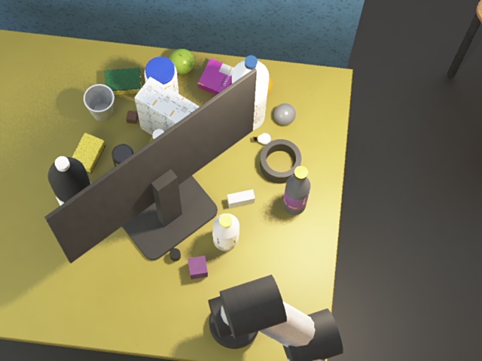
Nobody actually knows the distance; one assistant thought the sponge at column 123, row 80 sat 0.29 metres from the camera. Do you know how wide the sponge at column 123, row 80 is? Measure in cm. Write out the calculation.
Distance from the camera ~ 258.8 cm
Edge pixels: (122, 69), (123, 93)
Size in pixels = sqrt((123 - 122)**2 + (93 - 69)**2) = 24 px
Focal length ~ 990 px
Real size = distance from the camera * size in pixels / focal length = 258.8 * 24 / 990 = 6.3 cm
